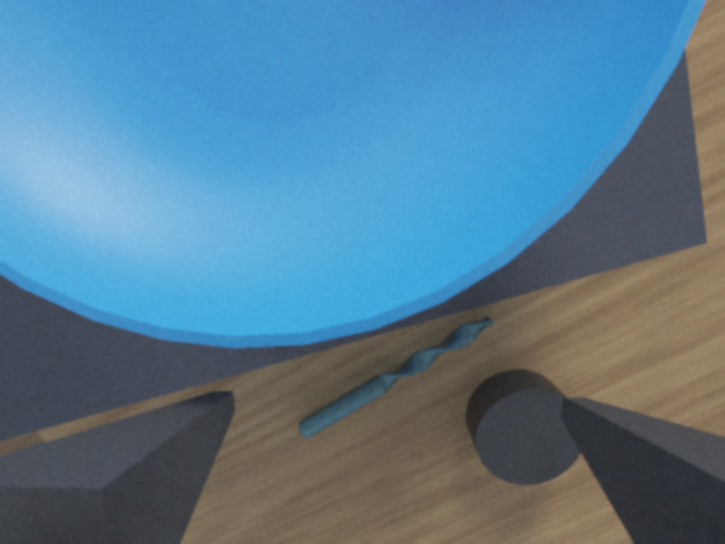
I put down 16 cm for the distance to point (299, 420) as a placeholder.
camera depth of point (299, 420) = 14.3 cm
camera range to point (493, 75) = 10.2 cm
